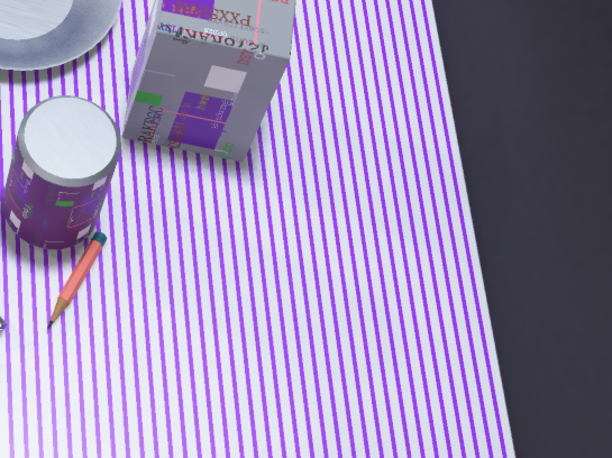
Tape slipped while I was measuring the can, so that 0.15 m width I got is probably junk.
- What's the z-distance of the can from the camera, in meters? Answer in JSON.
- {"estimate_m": 1.31}
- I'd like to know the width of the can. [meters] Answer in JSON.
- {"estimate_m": 0.07}
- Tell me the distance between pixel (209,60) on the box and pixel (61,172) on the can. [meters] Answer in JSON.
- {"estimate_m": 0.14}
